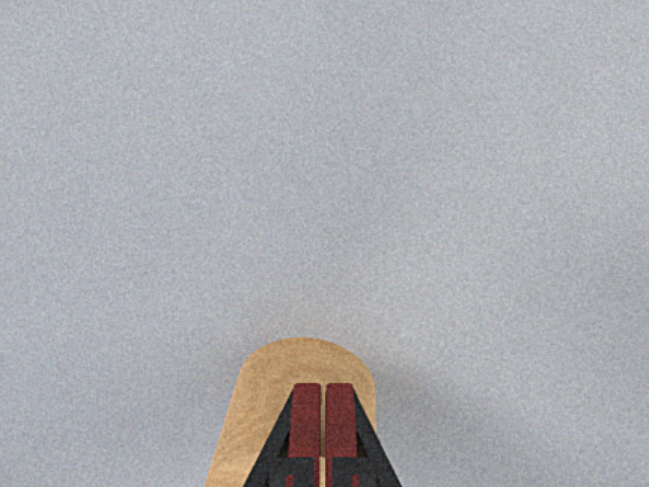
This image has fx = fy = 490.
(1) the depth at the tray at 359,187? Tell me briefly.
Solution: 11.2 cm.
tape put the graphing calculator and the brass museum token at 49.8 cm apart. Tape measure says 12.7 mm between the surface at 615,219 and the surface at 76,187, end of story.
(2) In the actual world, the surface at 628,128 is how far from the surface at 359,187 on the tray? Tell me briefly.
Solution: Roughly 5.8 cm in a straight line.
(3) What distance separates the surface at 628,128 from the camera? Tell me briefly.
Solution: Depth: 10.1 cm.
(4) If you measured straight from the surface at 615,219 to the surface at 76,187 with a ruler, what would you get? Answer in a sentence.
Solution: 12.7 mm can't be right. It looks like about 12.7 cm.
